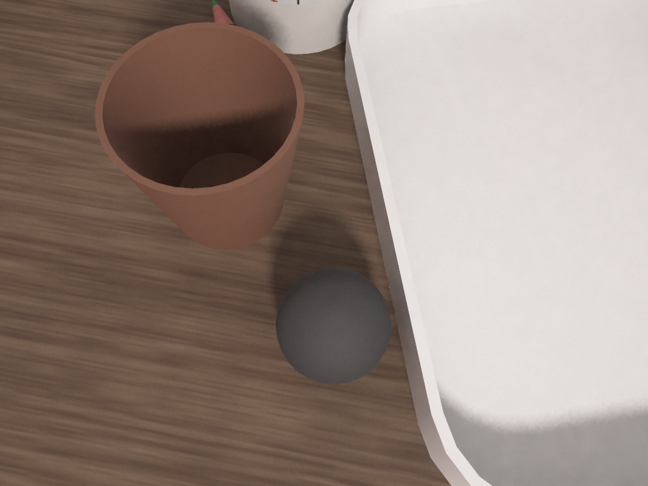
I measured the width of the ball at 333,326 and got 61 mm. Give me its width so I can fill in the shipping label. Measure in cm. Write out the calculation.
Real size: about 6.1 cm (given)
So the width is 6.1 cm.
